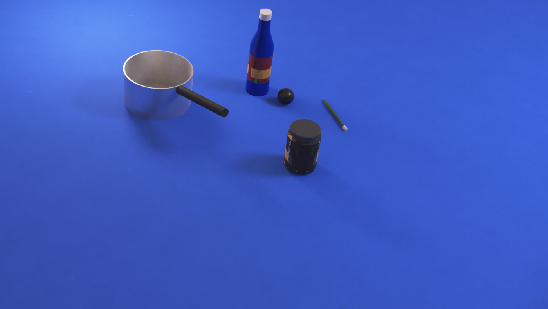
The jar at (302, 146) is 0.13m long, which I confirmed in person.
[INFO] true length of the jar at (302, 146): 0.13m.
